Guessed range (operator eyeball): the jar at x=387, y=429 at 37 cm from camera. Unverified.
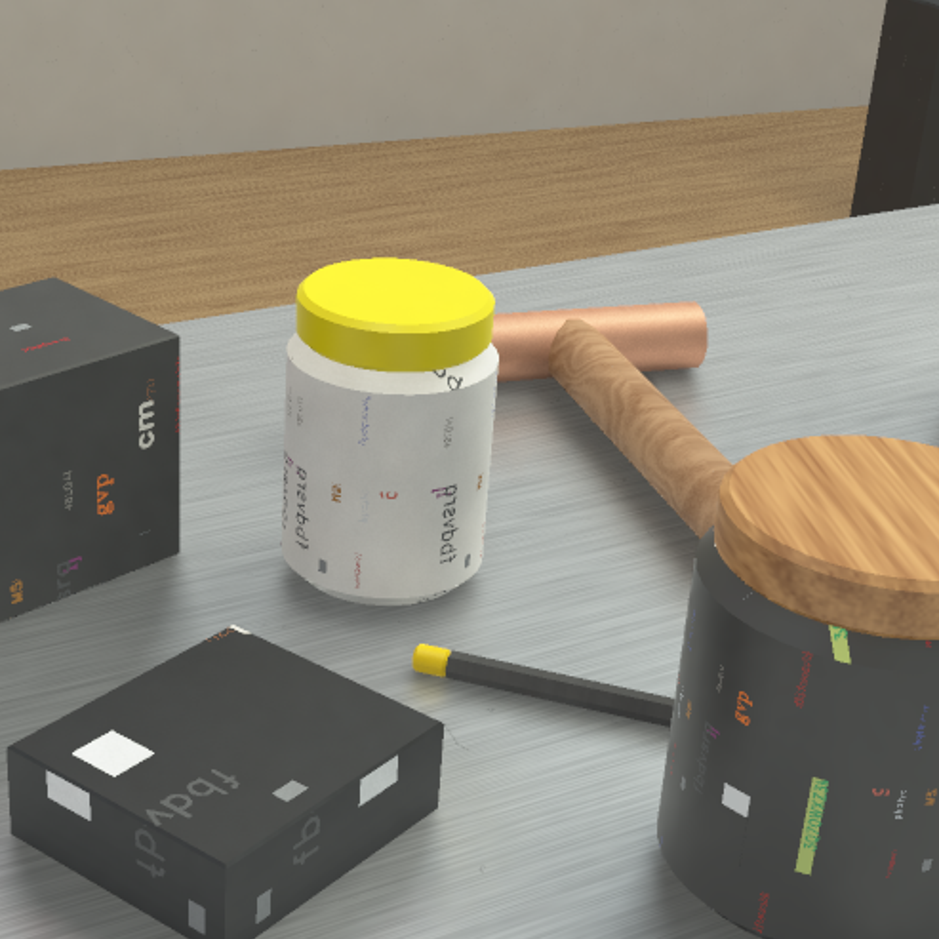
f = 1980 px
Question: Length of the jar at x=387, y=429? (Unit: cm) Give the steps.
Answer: Depth: about 60.9 cm
Endpoints: (385, 605), (394, 260)
Apparent size = sqrt((394 - 385)^2 + (605 - 260)^2) = 345 px
True size = depth * apparent size / focal length = 60.9 * 345 / 1980 = 10.6 cm
